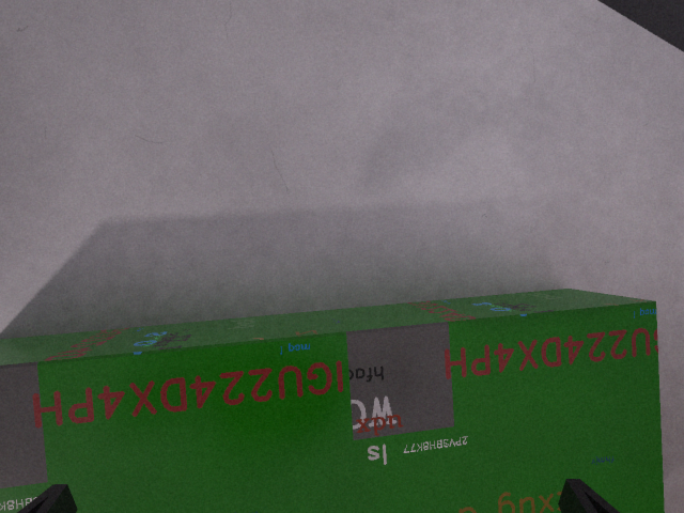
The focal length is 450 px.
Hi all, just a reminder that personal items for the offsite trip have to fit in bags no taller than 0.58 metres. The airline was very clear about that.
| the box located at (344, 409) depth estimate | 0.14 metres. |
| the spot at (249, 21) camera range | 0.18 metres. |
